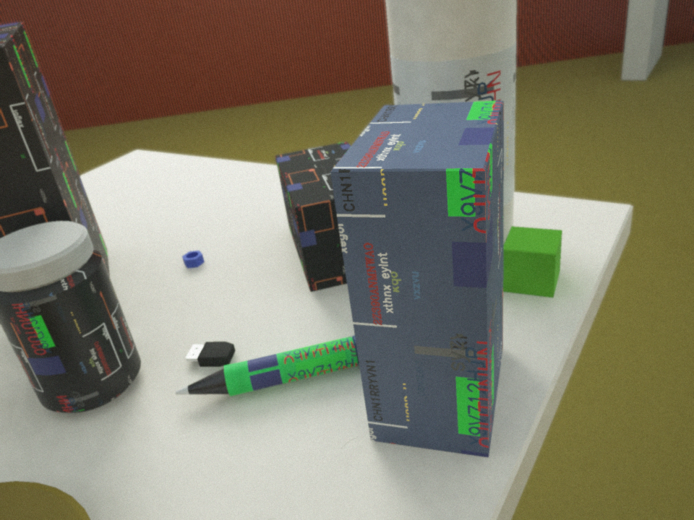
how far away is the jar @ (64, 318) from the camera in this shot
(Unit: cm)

33.6

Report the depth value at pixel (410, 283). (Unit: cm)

26.2

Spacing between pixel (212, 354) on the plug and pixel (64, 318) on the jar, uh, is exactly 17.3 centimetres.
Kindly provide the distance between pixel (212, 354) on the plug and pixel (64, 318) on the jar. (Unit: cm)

17.3

